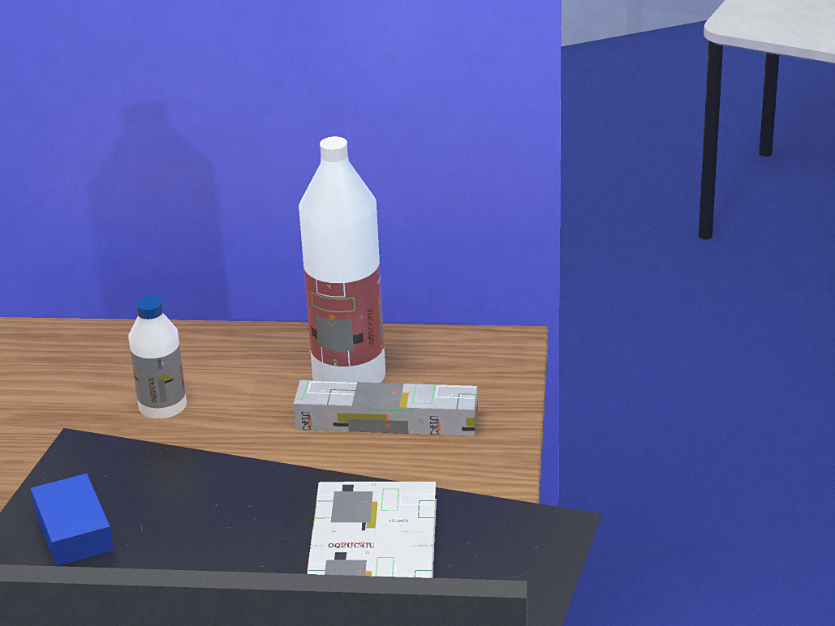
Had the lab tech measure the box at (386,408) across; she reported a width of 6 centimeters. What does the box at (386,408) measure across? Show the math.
Physical size ≈ 6.0 cm (as stated)
Answer: 6.0 cm
